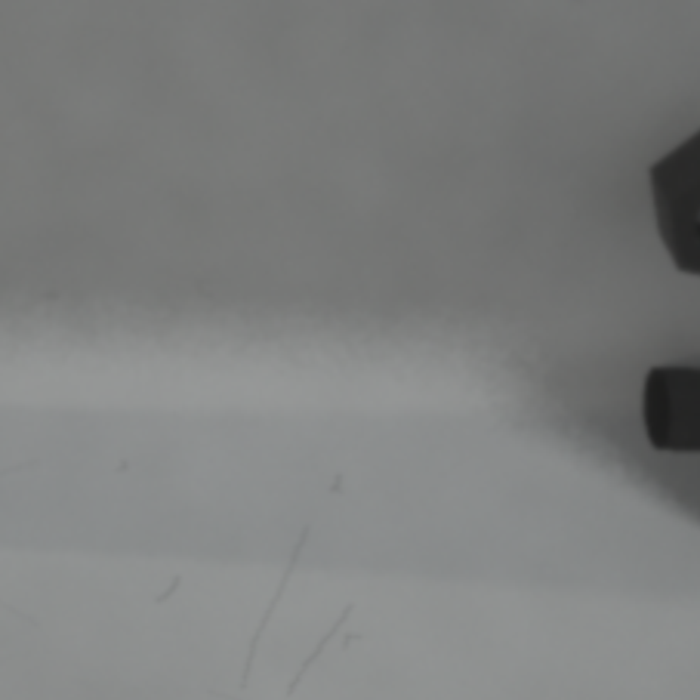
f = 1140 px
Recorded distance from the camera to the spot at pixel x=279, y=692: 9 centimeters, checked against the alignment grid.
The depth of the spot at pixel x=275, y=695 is 9 centimeters.
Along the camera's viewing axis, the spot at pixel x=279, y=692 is 9 centimeters out.
